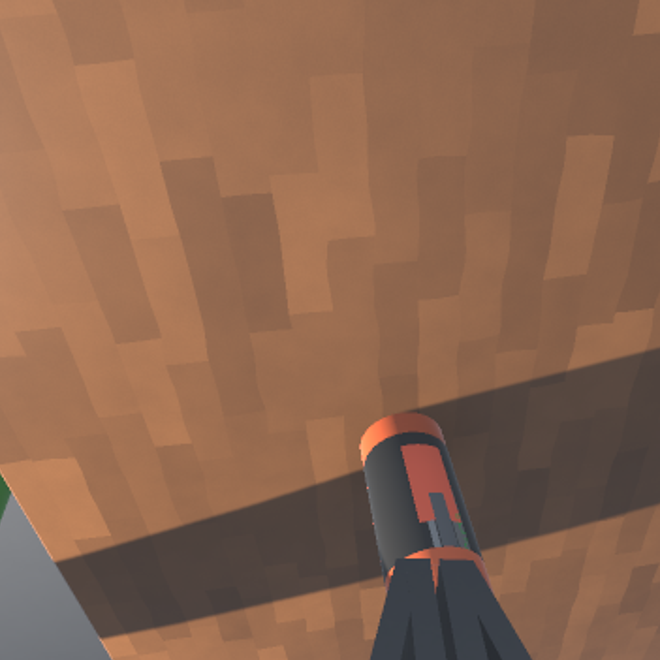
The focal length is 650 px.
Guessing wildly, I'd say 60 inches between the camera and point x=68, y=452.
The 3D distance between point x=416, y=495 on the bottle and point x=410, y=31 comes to 8 inches.
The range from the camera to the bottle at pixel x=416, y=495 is 12 inches.
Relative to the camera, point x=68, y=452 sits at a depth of 13 inches.
